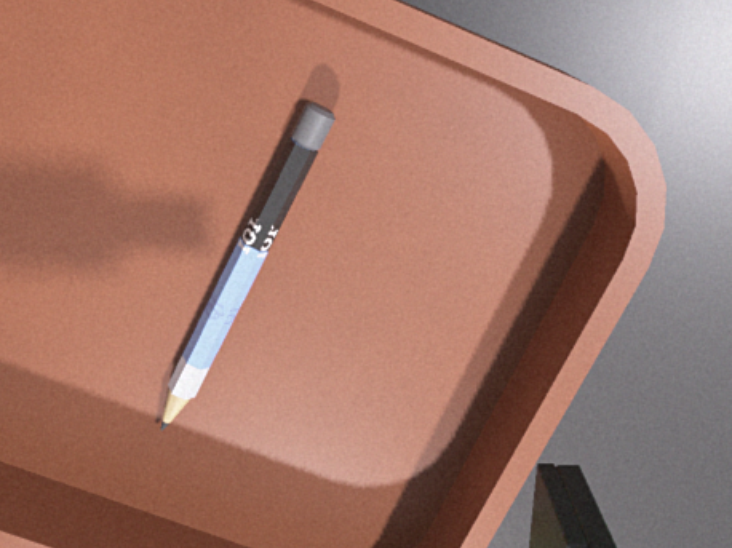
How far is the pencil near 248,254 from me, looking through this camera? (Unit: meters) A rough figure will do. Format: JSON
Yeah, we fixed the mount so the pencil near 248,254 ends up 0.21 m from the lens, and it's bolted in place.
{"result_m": 0.21}
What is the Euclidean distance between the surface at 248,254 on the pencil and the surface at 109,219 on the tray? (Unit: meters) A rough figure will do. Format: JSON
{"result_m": 0.04}
